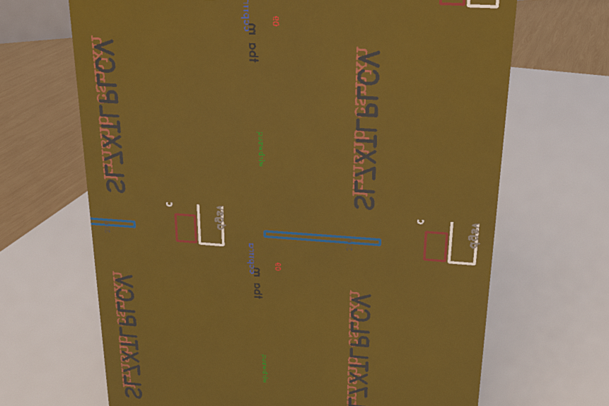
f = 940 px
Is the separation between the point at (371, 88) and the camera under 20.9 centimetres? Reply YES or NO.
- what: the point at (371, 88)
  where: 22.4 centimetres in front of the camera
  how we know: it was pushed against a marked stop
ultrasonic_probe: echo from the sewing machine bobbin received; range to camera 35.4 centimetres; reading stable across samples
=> NO
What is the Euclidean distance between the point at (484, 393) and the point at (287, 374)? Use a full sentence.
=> The direct distance between the point at (484, 393) and the point at (287, 374) works out to 12.3 centimetres.
